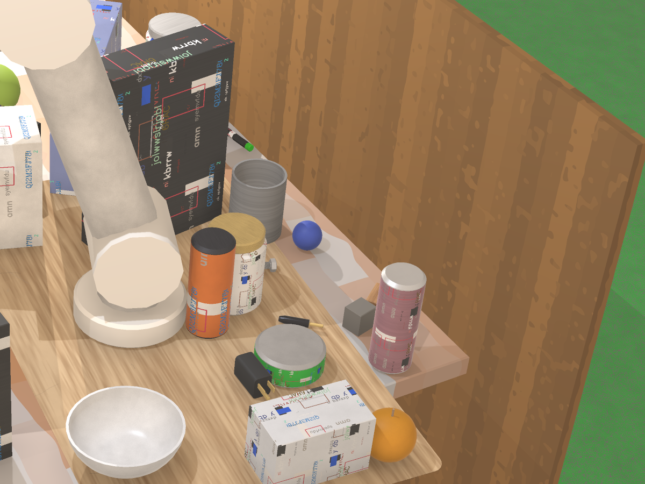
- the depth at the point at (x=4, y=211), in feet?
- Approximately 6.2 feet.
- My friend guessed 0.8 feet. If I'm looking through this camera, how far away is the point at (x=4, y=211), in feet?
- Close to 6.2 feet.
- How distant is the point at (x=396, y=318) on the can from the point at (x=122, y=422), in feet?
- About 1.1 feet apart.
